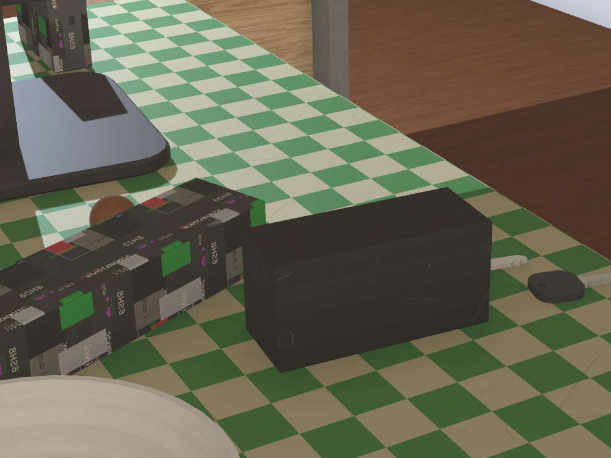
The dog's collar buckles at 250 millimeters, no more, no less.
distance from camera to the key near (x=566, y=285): 630 millimeters
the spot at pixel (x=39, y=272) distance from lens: 585 millimeters
